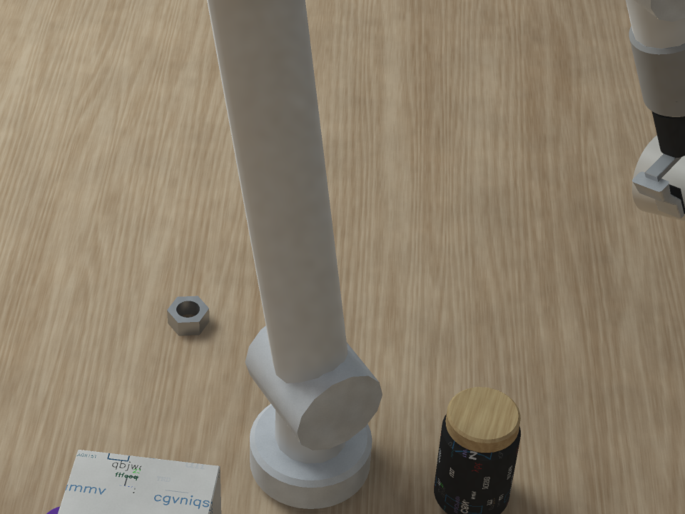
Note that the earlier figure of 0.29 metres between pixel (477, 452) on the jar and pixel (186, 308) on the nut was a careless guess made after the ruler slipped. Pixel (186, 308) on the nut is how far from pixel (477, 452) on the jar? The distance is about 0.334 metres.
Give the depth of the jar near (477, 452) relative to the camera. Looks like 1.126 metres.
